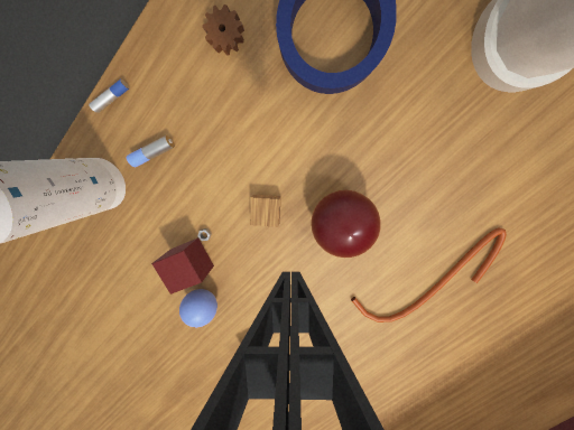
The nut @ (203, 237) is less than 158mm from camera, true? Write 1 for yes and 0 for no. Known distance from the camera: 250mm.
0
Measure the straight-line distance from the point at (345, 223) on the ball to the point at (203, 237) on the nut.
147mm.
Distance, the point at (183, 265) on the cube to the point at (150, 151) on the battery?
108mm.
